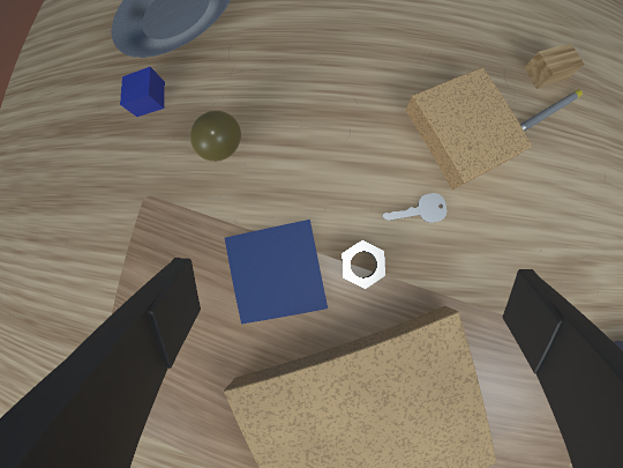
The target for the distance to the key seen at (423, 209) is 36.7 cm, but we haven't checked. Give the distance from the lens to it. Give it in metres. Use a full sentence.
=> The camera is separated from the key seen at (423, 209) by 0.271 metres.
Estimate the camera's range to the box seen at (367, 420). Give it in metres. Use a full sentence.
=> Seen from the camera, the box seen at (367, 420) lies at a depth of 0.229 metres.
